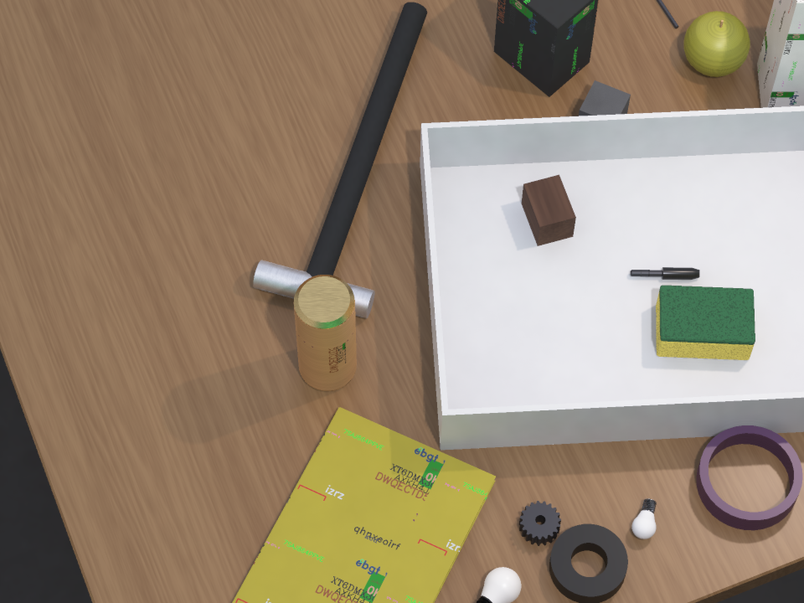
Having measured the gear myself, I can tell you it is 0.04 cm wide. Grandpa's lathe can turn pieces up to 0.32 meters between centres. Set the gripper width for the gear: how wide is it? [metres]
That 0.04 cm doesn't fit this picture. I'd estimate 0.04 meters.
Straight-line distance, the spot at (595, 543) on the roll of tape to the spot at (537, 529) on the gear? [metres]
0.05 meters.
